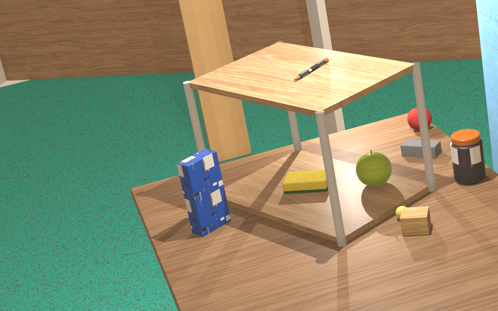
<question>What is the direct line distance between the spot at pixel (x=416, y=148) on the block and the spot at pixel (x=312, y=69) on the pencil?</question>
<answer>Roughly 0.38 metres in a straight line.</answer>
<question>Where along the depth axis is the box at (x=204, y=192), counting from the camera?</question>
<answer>It's 2.4 metres away.</answer>
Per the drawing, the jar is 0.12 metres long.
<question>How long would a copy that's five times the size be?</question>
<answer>It works out to 0.6 metres.</answer>
